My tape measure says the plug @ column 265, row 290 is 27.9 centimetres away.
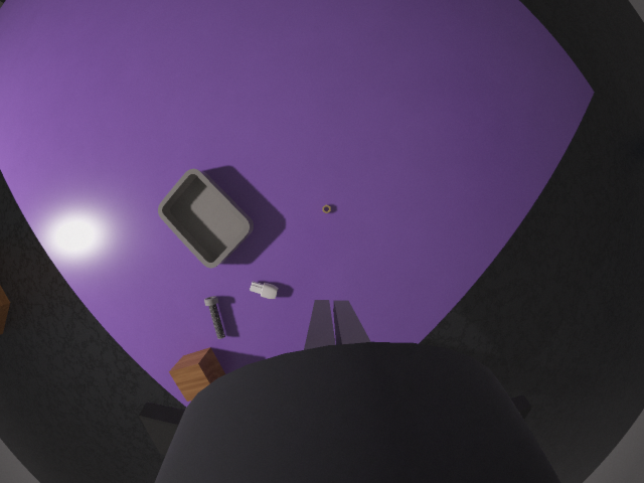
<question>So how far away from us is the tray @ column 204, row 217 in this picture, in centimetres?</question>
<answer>27.9</answer>
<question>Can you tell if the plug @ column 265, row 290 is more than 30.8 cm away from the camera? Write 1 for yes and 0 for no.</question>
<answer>0</answer>
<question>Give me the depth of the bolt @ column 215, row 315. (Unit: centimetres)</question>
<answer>28.1</answer>
